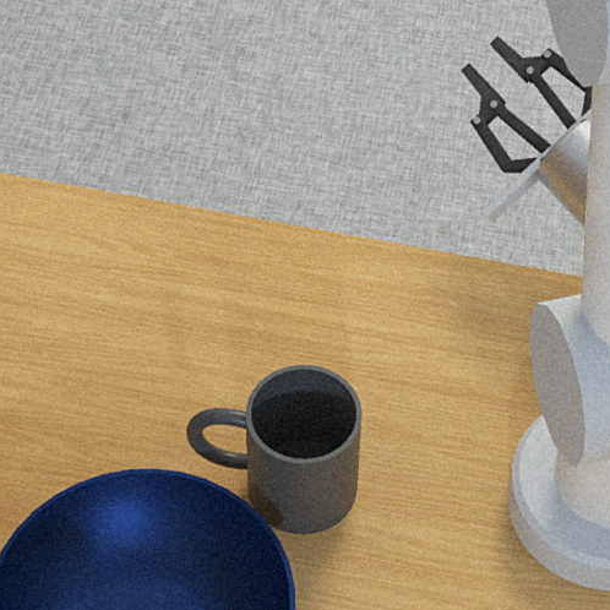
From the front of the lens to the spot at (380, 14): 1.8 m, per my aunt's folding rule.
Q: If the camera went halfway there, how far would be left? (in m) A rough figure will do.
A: 0.9 m
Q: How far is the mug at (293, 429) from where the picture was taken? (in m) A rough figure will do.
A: 0.88 m
